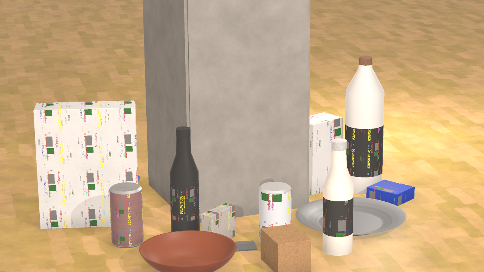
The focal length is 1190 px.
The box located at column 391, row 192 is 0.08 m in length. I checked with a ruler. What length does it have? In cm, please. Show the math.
Actual span ~ 8.0 cm (as stated)
Answer: 8.0 cm
